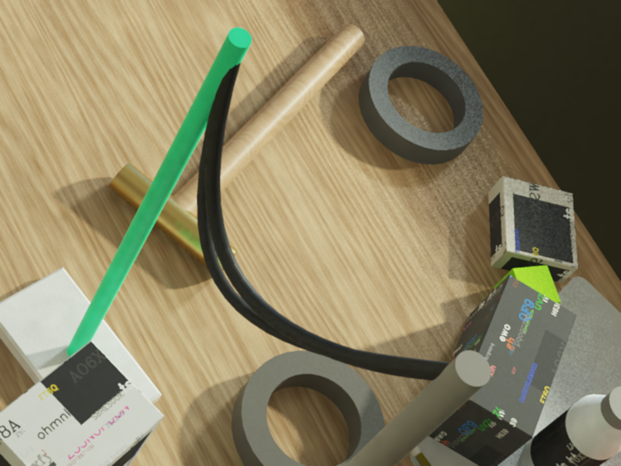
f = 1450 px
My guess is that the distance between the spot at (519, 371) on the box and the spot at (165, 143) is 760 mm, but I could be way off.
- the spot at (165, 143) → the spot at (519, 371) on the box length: 342 mm
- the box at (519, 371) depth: 1114 mm
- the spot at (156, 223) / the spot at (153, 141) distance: 88 mm
